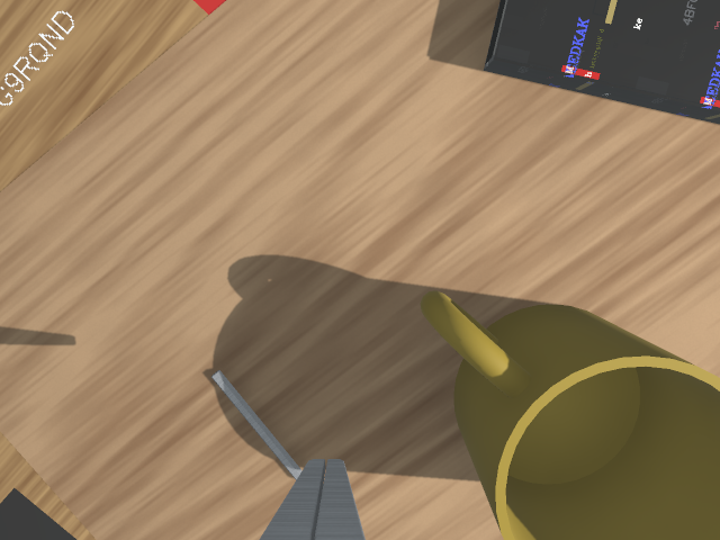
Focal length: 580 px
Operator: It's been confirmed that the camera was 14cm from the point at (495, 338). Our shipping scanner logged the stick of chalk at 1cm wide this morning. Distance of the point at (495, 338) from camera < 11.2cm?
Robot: no
